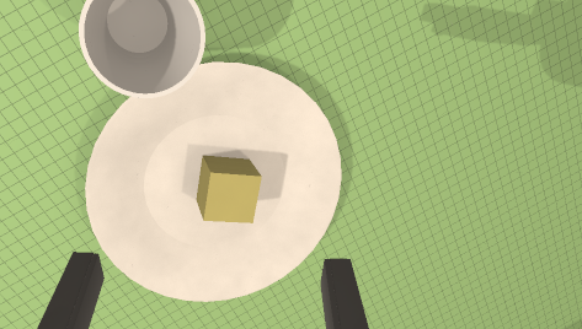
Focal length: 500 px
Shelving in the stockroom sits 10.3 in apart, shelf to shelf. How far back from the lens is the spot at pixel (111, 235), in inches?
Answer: Around 16.8 in.
